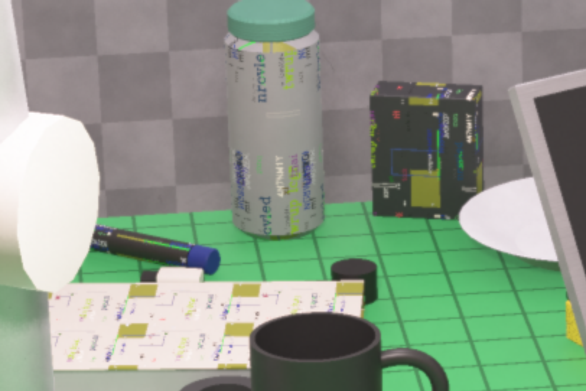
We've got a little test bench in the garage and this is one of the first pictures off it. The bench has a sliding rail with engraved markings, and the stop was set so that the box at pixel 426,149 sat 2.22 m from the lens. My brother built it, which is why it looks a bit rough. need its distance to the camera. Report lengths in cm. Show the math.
Distance = 222.0 cm (as stated)
So the depth is 222.0 cm.
